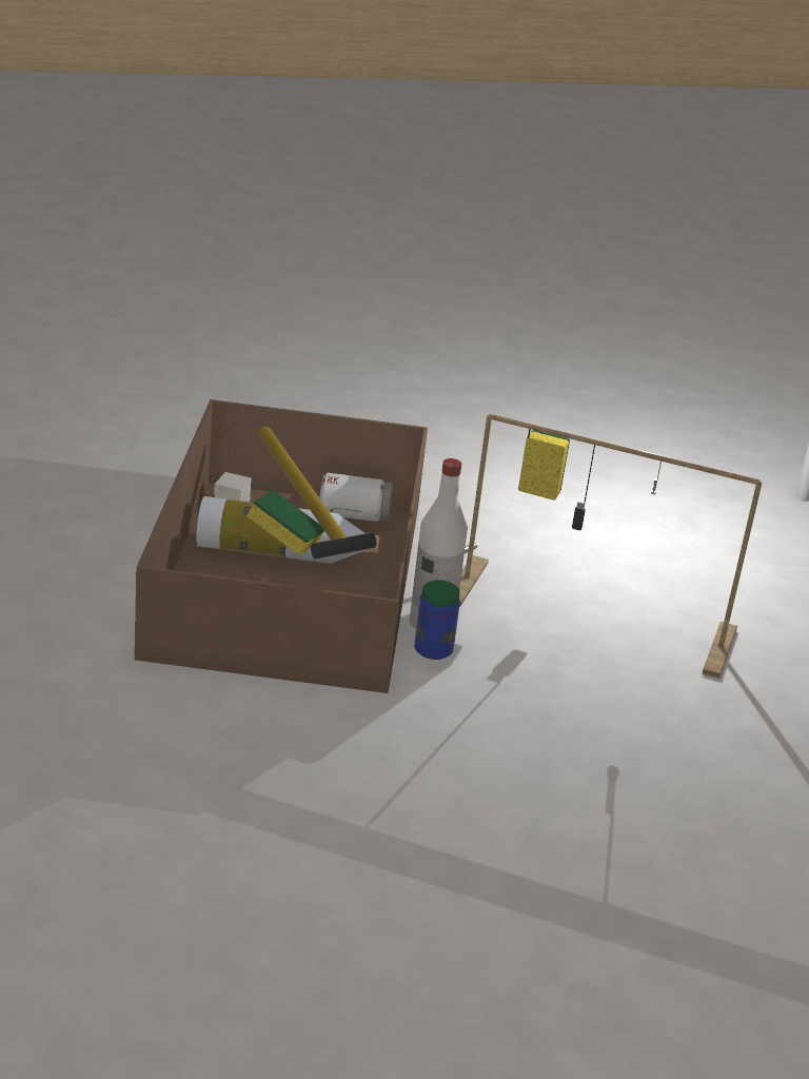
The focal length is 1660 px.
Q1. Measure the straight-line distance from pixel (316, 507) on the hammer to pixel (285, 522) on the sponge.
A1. 0.08 meters

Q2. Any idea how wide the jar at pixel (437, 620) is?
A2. 0.06 meters

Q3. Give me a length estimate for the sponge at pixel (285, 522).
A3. 0.12 meters

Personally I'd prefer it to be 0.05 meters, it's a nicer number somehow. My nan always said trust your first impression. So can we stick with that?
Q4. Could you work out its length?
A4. 0.12 meters

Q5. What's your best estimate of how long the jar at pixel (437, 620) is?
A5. 0.13 meters

